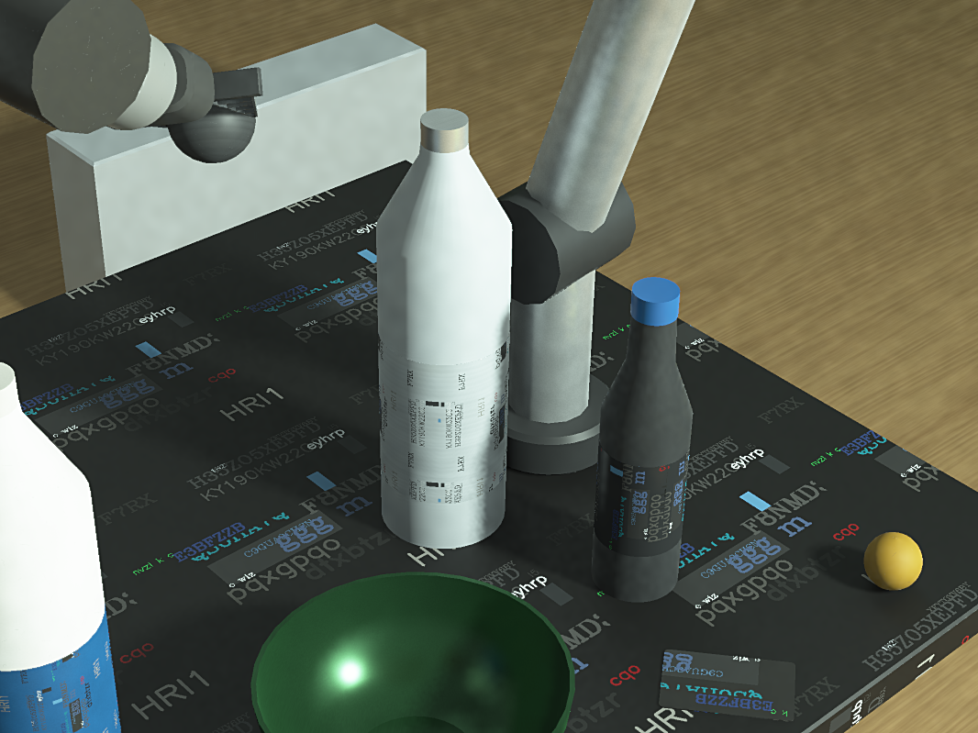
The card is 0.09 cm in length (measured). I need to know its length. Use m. That 0.09 cm doesn't fit this picture. I'd estimate 0.09 meters.
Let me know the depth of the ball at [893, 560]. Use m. 1.31 meters
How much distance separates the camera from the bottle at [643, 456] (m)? 1.24 meters
